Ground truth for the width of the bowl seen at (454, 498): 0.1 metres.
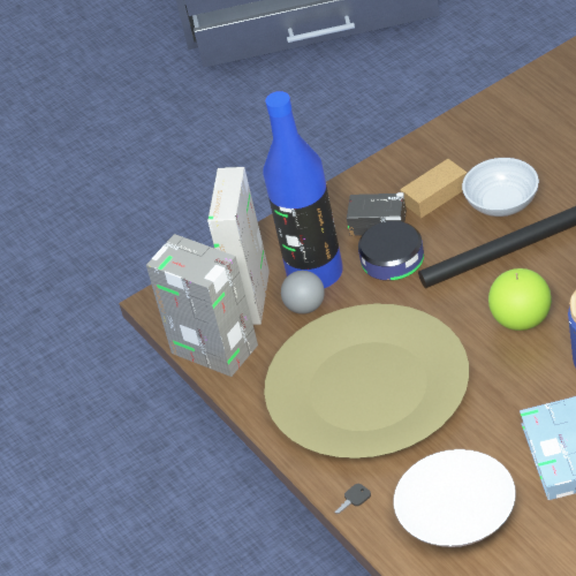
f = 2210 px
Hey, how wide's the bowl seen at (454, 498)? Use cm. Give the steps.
Physical size = 10.0 cm, as given
So the width is 10.0 cm.
